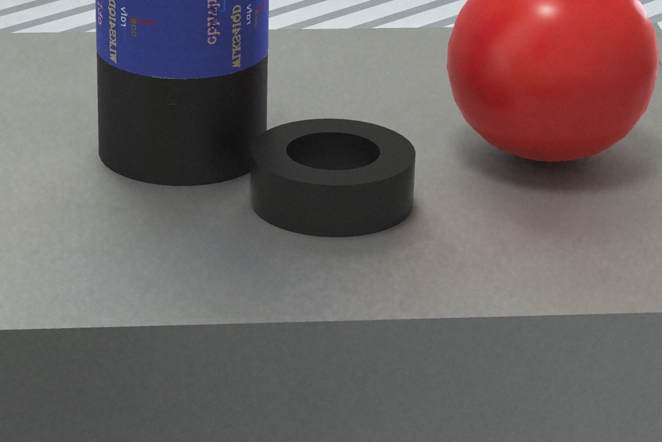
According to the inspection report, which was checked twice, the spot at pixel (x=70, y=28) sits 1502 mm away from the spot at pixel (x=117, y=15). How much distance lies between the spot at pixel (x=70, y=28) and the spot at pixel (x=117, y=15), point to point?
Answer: 1502 mm.
